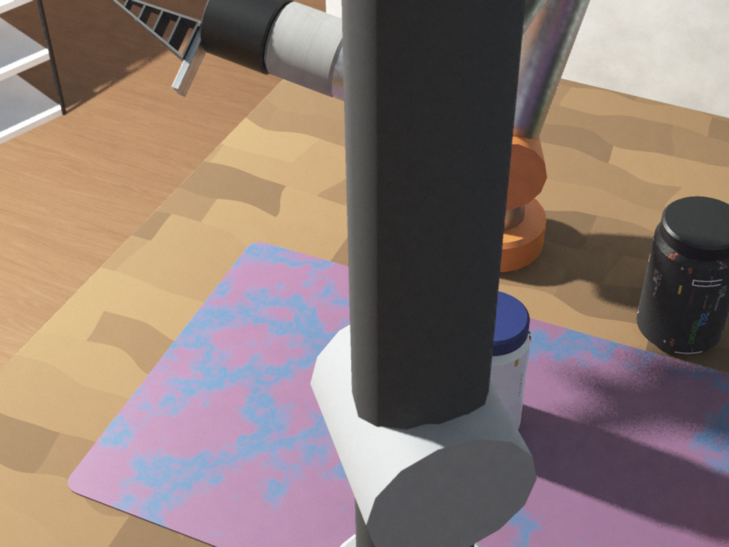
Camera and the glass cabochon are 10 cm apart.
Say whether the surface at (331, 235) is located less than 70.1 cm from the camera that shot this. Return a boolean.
False
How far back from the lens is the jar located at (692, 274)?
87.5 cm.
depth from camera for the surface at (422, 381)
54.4 cm.
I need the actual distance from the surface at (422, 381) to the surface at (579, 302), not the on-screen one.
47.1 cm.
